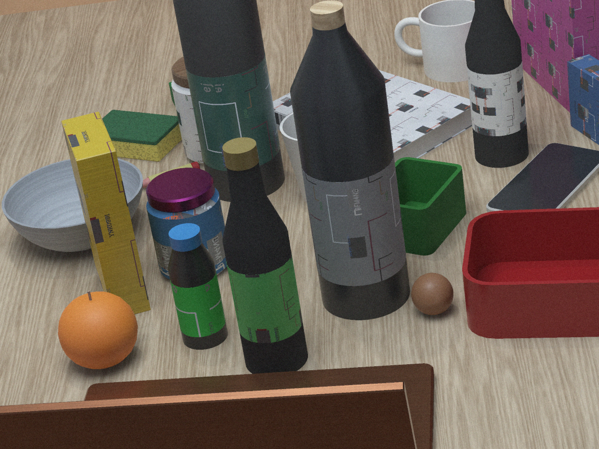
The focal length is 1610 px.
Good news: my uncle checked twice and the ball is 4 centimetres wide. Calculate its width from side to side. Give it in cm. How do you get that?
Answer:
Real size = 4.0 cm (your figure)
Answer: 4.0 cm
